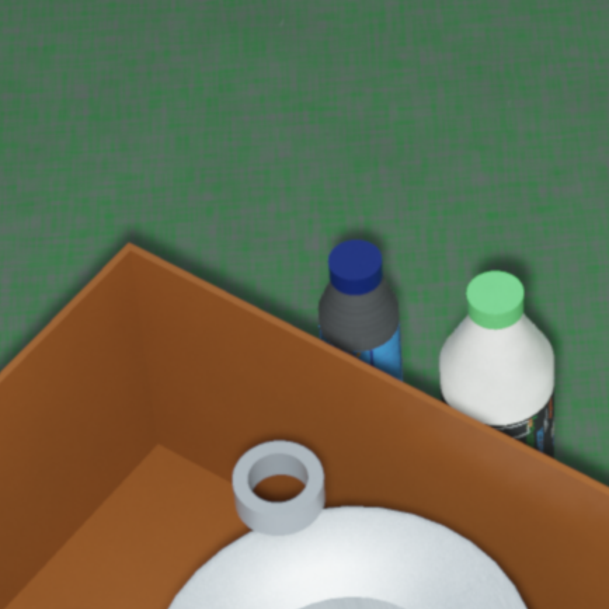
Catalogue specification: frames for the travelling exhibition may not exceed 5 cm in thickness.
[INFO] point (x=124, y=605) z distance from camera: 188 cm
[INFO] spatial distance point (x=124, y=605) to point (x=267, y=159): 35 cm
